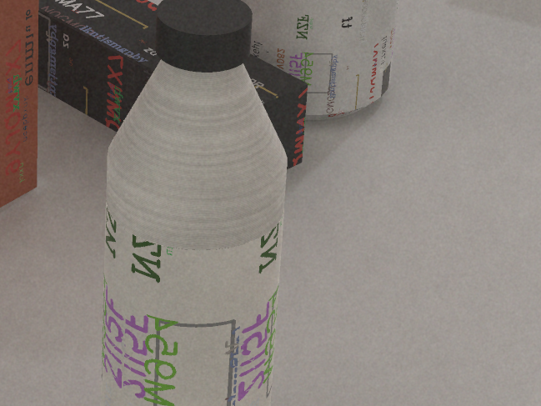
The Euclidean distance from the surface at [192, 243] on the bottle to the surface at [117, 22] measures 11.2 inches.
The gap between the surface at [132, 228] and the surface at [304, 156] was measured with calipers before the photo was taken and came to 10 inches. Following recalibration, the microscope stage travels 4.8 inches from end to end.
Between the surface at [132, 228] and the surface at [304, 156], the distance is 10 inches.
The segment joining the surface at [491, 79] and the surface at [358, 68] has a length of 3.1 inches.
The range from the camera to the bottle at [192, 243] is 29.9 inches.
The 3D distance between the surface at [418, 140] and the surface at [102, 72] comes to 5.3 inches.
